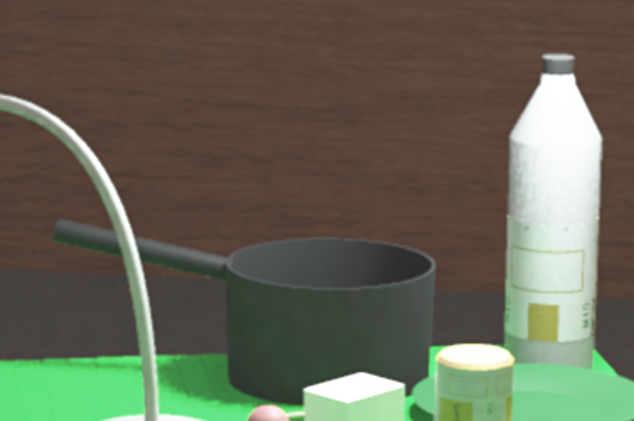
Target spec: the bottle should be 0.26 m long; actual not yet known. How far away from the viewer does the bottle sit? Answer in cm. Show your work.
Real span ≈ 29.8 cm
Opposite edges: (548, 363), (558, 55)
Span in the image = √((558 - 548)² + (363 - 55)²) = 308 px
Focal length ≈ 3010 px
Depth = focal length · real span / span in the image = 3010 · 29.8 / 308 = 291.2 cm
